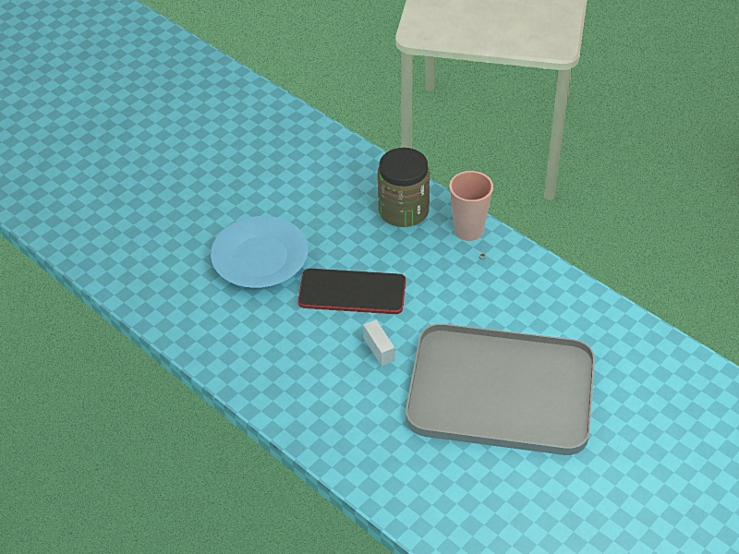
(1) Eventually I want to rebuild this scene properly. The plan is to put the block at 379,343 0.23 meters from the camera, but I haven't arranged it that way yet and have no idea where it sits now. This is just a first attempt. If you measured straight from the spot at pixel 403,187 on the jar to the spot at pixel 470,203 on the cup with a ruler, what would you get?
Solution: Around 0.11 meters
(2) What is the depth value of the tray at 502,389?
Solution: Around 1.69 meters
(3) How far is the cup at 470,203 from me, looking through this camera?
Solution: Around 1.81 meters
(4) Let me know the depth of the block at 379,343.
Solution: Around 1.72 meters
